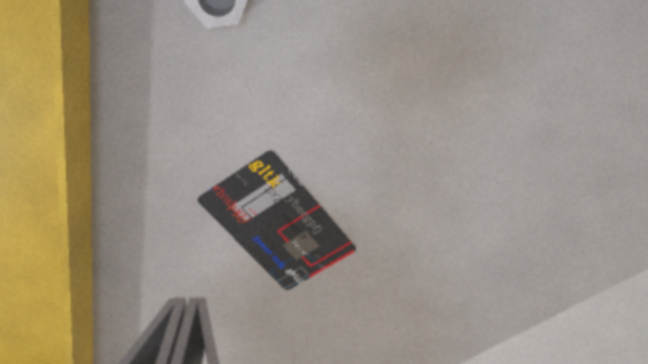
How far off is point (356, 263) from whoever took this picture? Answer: The depth is 35.9cm.
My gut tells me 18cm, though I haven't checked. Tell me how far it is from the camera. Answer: Around 35.9cm.
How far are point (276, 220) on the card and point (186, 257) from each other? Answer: My estimate is 6cm.
